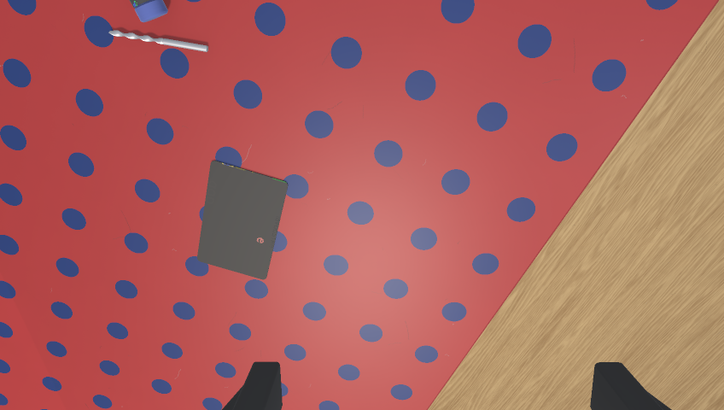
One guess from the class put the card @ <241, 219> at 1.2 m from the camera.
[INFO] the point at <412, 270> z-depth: 0.355 m.
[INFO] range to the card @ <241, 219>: 0.349 m.
